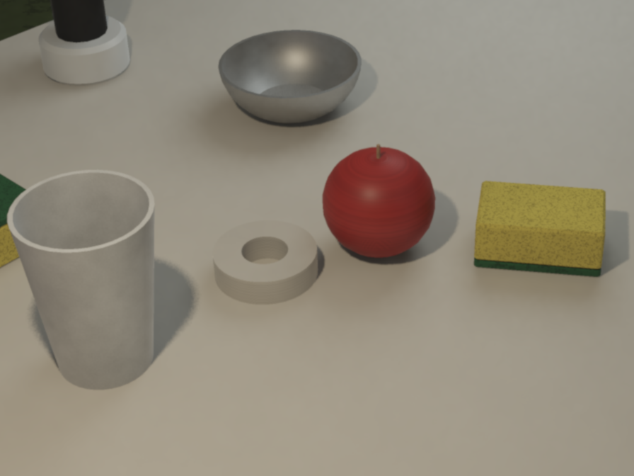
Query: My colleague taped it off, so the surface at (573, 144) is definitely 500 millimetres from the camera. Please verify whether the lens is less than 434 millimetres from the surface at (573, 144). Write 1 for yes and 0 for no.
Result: 0
